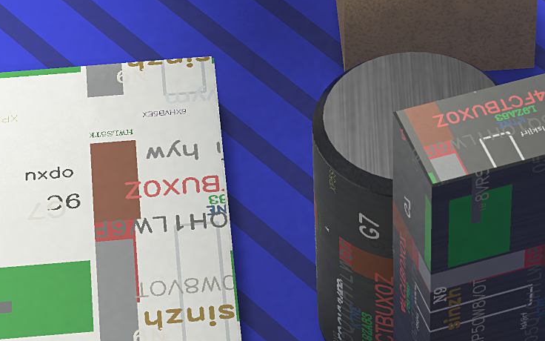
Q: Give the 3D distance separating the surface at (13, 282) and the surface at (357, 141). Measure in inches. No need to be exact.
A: 6
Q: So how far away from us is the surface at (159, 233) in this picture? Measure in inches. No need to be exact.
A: 44
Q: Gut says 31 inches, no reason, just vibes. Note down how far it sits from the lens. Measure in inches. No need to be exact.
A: 44
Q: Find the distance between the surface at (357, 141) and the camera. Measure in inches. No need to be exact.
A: 40
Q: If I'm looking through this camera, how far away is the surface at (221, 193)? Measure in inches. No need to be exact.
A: 44
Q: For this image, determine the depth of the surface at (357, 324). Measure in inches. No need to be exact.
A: 42
